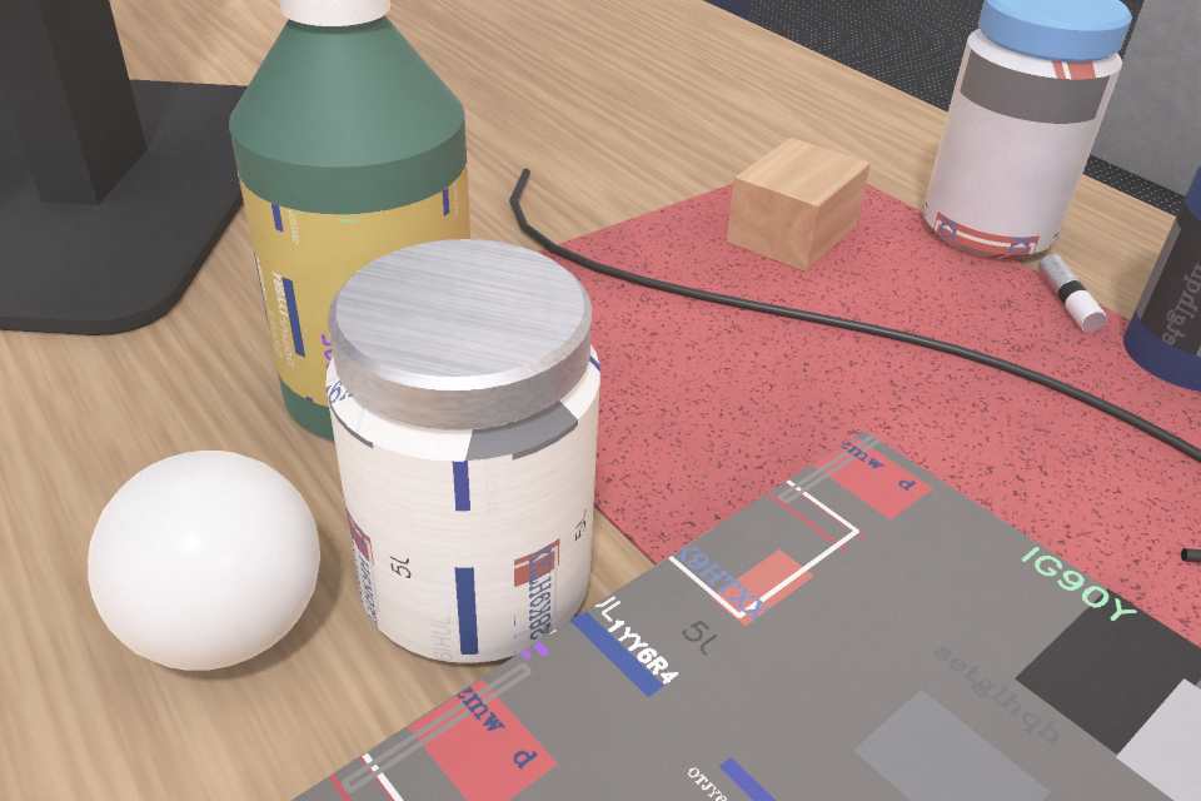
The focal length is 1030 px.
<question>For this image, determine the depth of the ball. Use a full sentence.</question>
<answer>The z-distance from the camera to the ball is 9.6in.</answer>
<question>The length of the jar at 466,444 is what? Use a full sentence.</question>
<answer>The longest visible dimension of the jar at 466,444 is 4.4in.</answer>
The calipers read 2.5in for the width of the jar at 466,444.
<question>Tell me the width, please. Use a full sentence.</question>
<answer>Edge to edge, the jar at 466,444 spans 2.5in.</answer>
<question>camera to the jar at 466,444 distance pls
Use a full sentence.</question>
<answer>The distance between the lens and the jar at 466,444 is 9.1in.</answer>
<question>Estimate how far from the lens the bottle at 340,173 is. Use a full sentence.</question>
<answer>The bottle at 340,173 sits 11.3in from the camera.</answer>
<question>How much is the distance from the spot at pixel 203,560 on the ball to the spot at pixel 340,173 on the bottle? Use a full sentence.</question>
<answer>Between the spot at pixel 203,560 on the ball and the spot at pixel 340,173 on the bottle, the distance is 4.4in.</answer>
